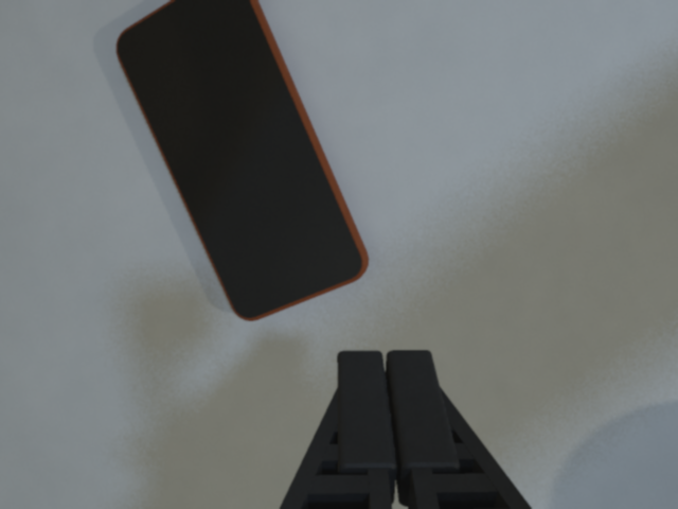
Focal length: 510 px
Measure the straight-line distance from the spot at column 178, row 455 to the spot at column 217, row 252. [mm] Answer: 116 millimeters
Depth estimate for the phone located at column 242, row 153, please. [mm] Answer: 223 millimeters
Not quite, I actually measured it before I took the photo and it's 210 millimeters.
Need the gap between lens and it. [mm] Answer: 210 millimeters
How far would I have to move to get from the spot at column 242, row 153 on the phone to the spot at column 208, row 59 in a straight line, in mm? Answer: 40 millimeters
